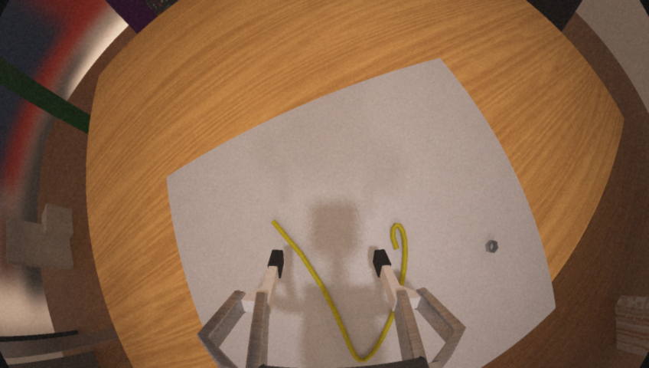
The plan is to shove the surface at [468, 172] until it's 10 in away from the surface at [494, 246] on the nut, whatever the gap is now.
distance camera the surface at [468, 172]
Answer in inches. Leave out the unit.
8.6
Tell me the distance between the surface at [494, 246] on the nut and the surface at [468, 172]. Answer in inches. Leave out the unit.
3.5
